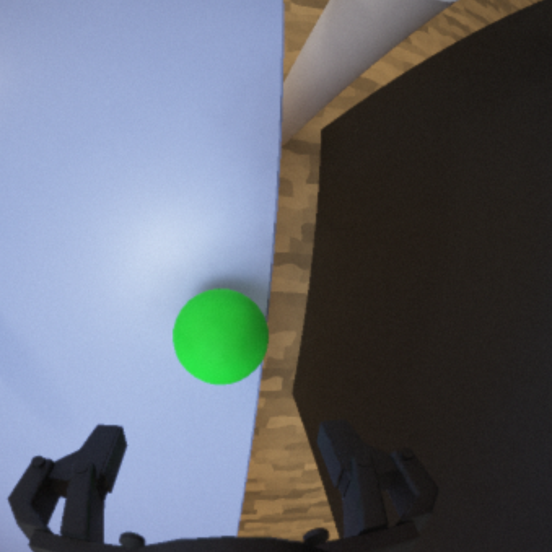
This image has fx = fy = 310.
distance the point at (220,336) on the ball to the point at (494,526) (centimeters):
34.2
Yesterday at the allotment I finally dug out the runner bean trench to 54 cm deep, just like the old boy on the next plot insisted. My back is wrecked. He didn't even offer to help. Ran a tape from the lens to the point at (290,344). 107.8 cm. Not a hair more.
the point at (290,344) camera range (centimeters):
107.8
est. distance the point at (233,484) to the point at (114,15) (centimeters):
42.3
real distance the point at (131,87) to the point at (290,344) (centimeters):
99.4
